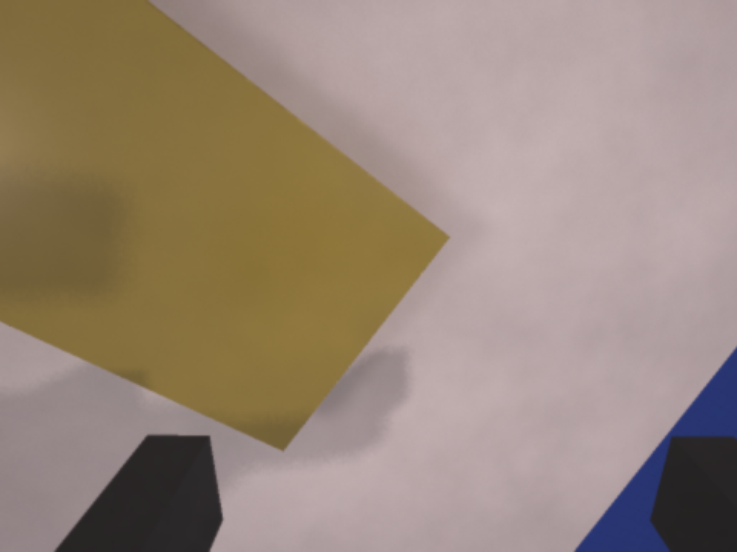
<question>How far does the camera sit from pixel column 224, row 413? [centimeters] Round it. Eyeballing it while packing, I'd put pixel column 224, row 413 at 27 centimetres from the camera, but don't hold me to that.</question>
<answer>16 centimetres</answer>
